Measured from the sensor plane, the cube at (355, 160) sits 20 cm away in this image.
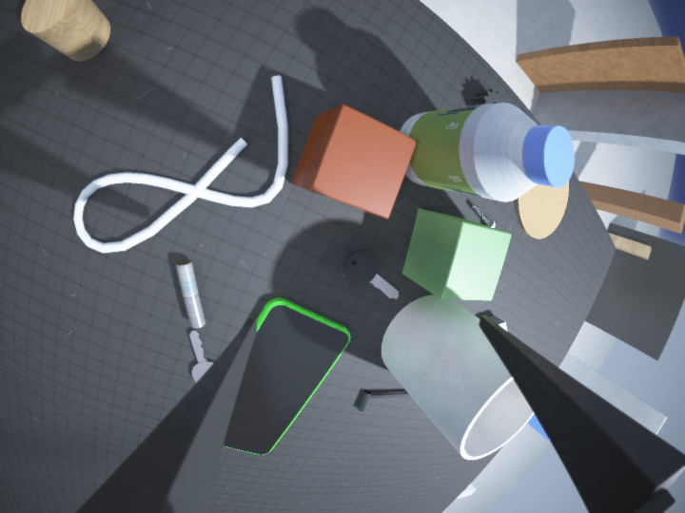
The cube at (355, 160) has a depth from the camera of 20 cm.
